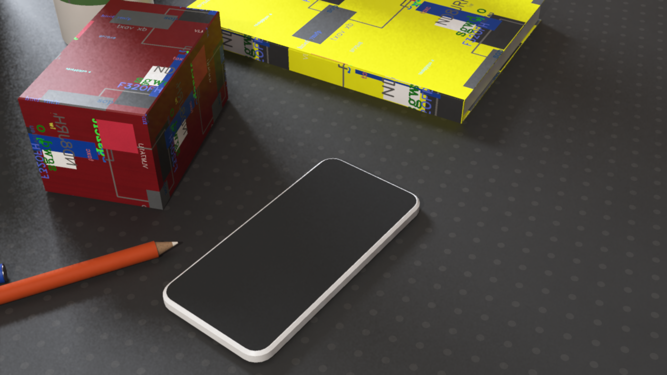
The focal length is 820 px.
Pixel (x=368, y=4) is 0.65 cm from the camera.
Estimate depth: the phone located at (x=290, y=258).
0.45 m.

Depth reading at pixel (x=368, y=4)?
About 0.652 m, going by the photo. Is 0.65 cm a typo?

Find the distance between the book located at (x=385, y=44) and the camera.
0.605 m.

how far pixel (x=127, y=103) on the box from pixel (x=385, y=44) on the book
0.221 m.

